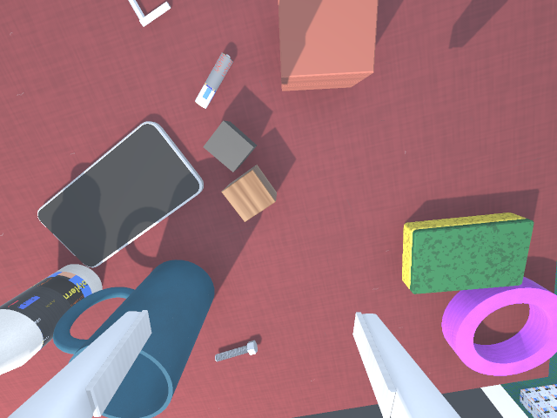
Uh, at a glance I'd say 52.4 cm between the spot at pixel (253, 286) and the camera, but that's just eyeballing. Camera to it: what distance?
27 cm
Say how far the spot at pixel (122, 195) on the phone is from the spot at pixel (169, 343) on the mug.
14 cm
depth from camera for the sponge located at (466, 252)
22.6 cm
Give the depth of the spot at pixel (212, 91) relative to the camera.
20.5 cm
